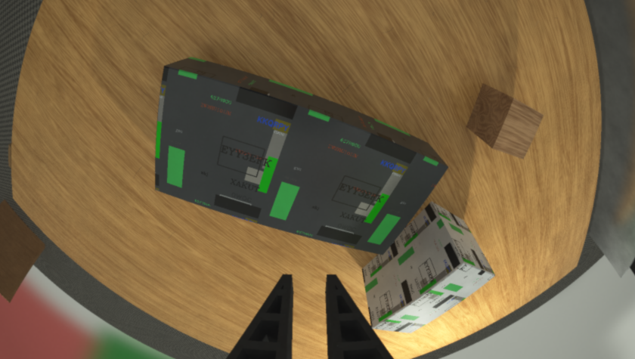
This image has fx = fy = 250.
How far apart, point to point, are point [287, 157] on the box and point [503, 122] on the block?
0.181 m

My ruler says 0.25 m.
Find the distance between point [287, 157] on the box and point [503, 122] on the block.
0.25 m

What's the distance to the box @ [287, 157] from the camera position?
0.256 m

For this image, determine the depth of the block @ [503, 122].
0.233 m

